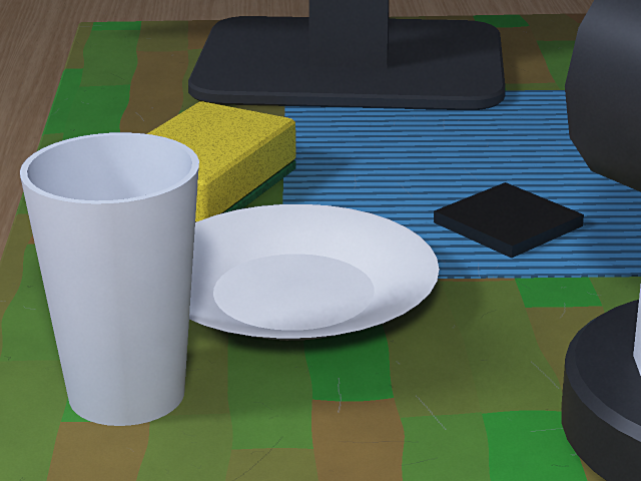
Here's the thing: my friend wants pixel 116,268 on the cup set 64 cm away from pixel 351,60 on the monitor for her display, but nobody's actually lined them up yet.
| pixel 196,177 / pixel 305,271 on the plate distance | 16.4 cm |
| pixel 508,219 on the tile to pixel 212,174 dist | 16.7 cm |
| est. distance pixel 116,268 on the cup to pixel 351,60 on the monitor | 46.4 cm |
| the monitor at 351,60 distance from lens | 104.6 cm |
